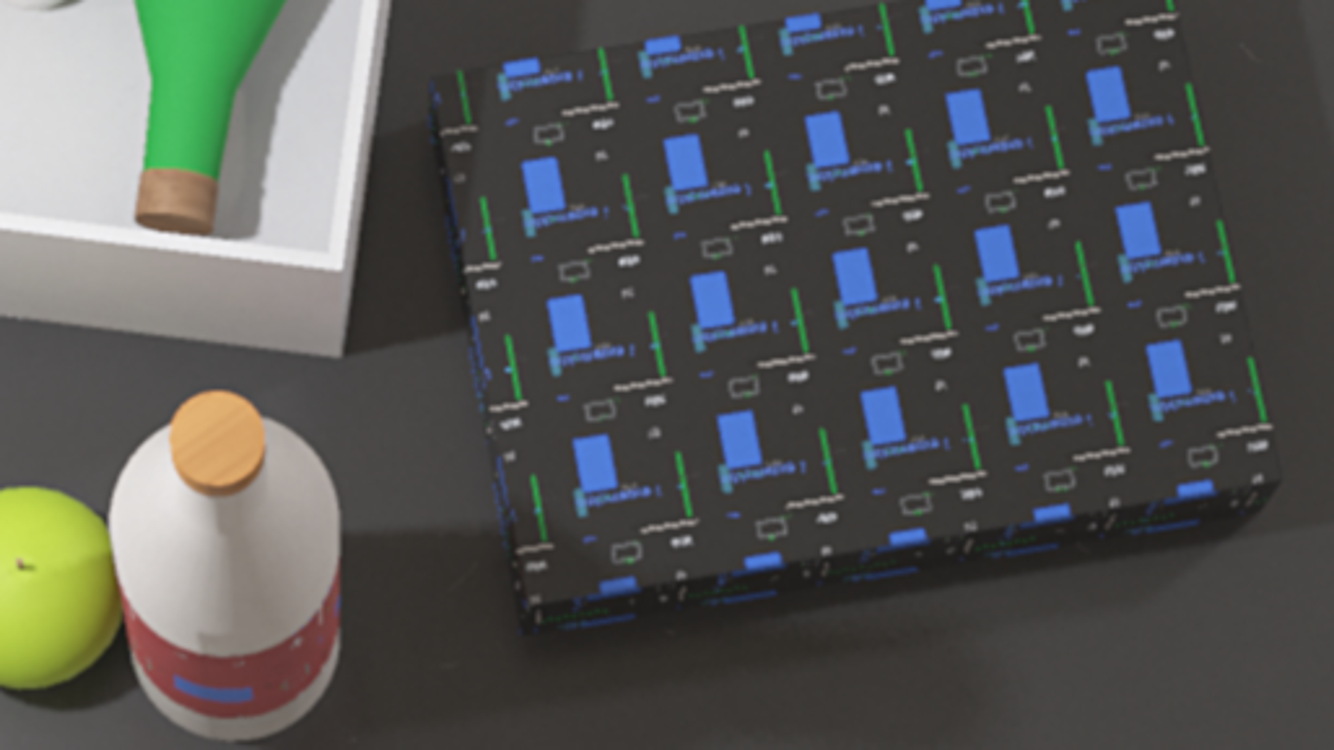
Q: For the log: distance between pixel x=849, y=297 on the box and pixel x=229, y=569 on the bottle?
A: 1 foot
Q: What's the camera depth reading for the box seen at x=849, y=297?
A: 6.5 feet
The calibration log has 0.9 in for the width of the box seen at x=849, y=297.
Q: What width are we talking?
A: I think there's been a mix-up: it looks like 0.9 feet, not 0.9 in.
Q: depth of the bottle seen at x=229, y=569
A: 5.9 feet
